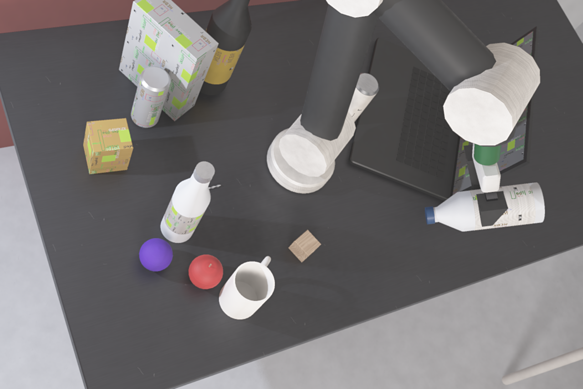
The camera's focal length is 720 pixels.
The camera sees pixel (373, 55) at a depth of 64 inches.
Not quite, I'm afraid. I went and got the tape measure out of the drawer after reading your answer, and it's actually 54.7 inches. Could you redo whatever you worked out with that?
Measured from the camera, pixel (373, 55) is 54.7 inches away.
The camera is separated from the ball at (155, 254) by 40.8 inches.
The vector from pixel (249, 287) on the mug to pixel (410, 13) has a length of 19.1 inches.
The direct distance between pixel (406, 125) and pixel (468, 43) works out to 19.2 inches.
